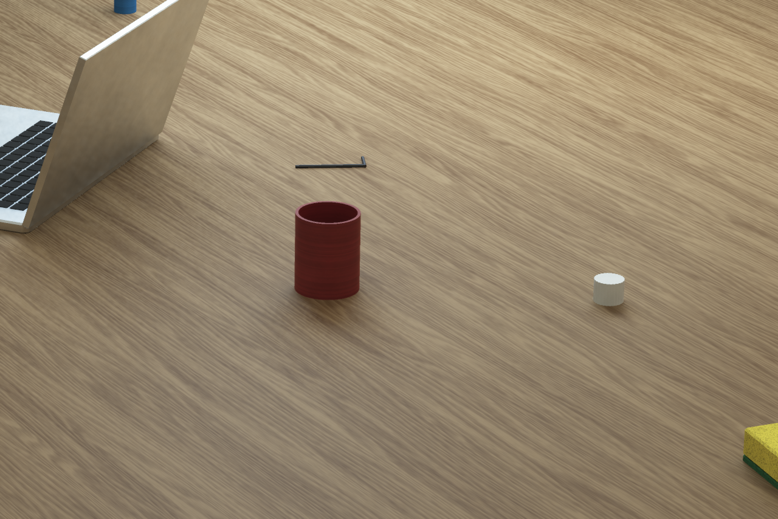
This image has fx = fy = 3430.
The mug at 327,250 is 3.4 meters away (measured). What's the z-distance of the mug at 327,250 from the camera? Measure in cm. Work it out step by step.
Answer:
Distance from the camera ≈ 340.0 cm, as given
No estimate is needed, so the answer is 340.0 cm.
